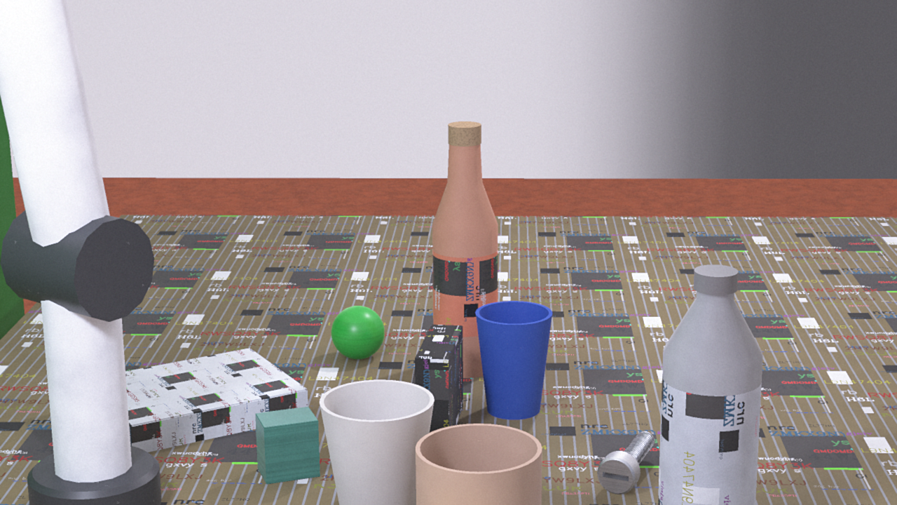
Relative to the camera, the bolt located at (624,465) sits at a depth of 117.3 centimetres.
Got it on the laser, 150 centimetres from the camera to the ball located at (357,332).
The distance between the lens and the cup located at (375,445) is 115.1 centimetres.
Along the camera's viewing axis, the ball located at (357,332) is 150 centimetres out.
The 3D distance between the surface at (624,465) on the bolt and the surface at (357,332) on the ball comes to 37.6 centimetres.
